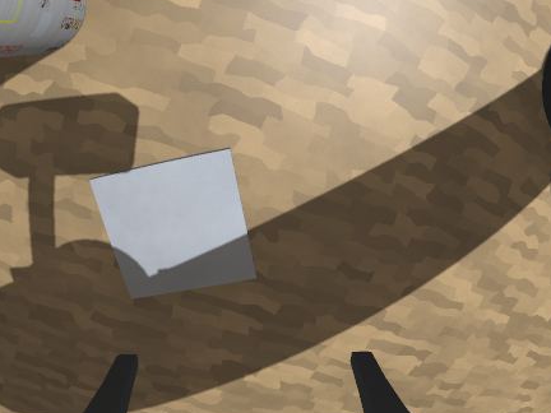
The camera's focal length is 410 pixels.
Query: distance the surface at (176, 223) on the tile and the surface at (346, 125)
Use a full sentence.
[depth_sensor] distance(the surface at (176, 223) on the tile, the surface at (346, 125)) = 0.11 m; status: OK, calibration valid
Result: Taking depth into account, the surface at (176, 223) on the tile and the surface at (346, 125) are 0.11 m apart.
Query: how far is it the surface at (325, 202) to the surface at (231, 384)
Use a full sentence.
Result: A straight line from the surface at (325, 202) to the surface at (231, 384) would be 0.155 m long.
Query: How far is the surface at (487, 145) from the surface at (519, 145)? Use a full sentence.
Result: Going straight from the surface at (487, 145) to the surface at (519, 145) covers 0.026 m.
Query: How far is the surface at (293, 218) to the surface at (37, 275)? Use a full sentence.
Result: Going straight from the surface at (293, 218) to the surface at (37, 275) covers 0.173 m.
